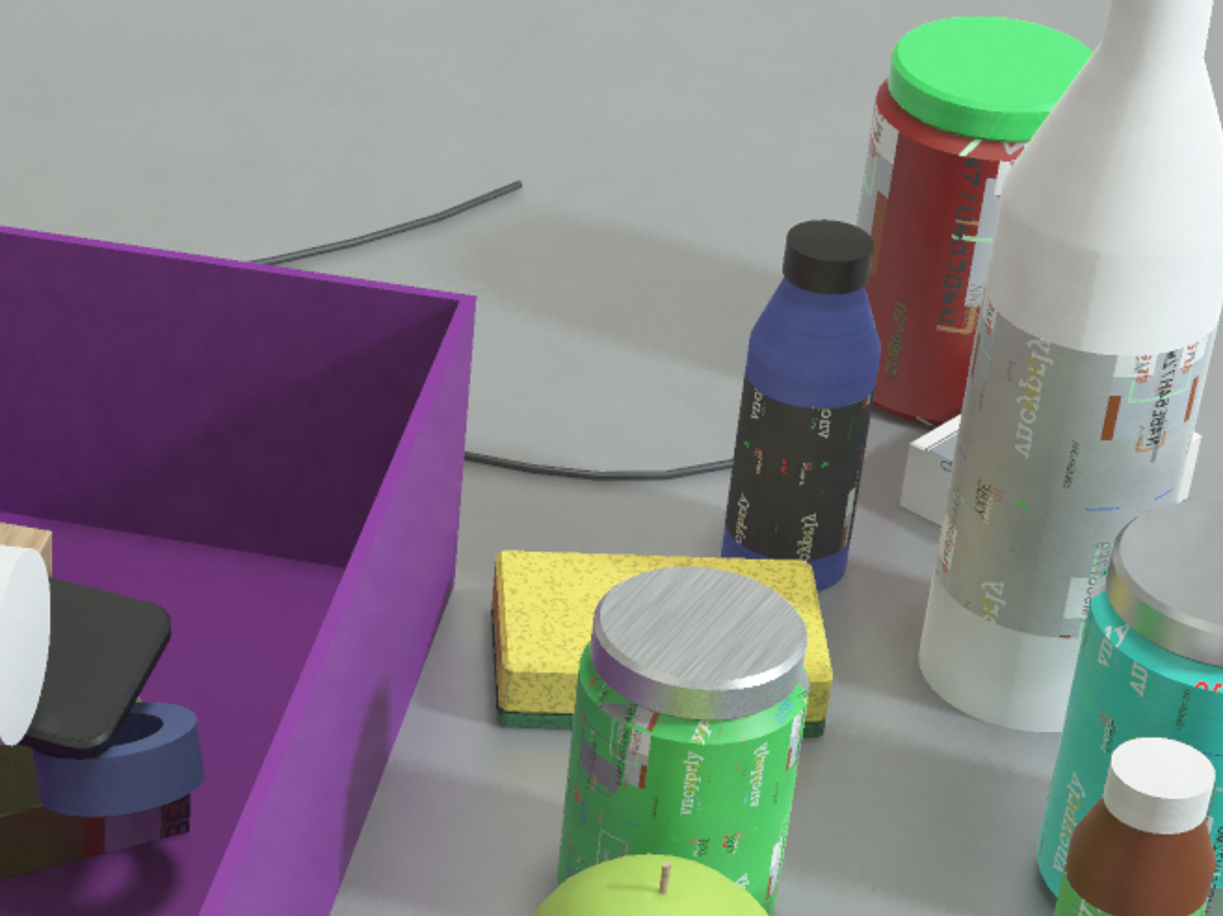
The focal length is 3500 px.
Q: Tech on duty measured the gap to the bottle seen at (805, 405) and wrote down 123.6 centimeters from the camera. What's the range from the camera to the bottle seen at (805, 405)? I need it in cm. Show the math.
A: Distance from the camera = 123.6 cm (your figure)
So the depth is 123.6 cm.
